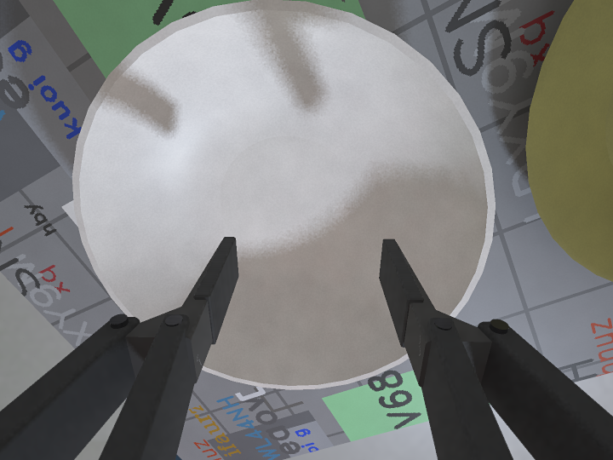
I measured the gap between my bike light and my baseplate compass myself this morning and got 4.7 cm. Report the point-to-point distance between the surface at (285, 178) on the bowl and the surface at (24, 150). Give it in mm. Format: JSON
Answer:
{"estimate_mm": 142}
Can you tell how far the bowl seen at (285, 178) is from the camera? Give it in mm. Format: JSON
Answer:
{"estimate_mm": 190}
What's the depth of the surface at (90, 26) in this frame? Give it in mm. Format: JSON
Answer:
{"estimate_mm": 169}
